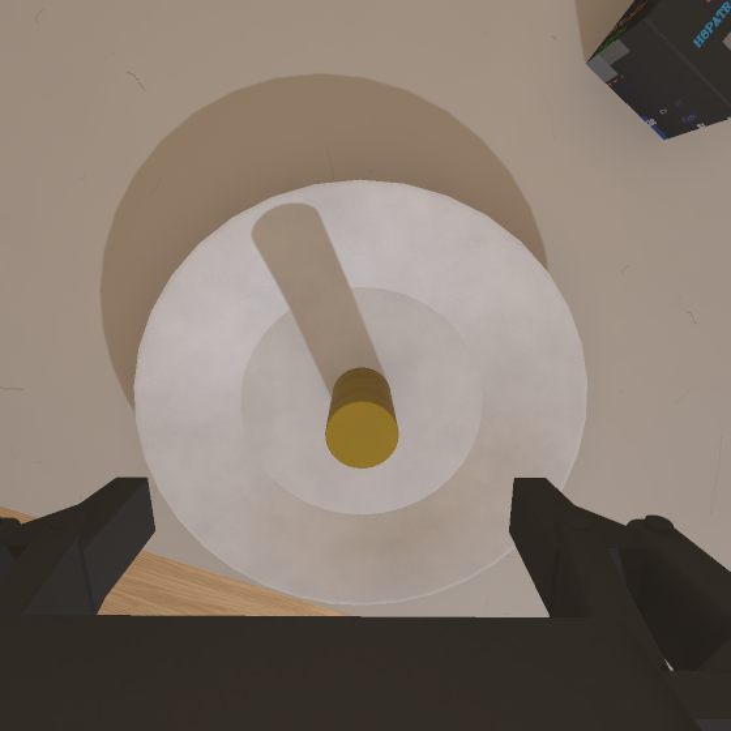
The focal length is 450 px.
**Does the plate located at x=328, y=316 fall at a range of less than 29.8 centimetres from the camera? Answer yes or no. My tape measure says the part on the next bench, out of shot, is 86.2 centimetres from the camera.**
Yes.

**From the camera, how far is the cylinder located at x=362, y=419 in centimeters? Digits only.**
21.4

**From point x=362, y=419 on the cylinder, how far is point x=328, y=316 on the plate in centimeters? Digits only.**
7.3

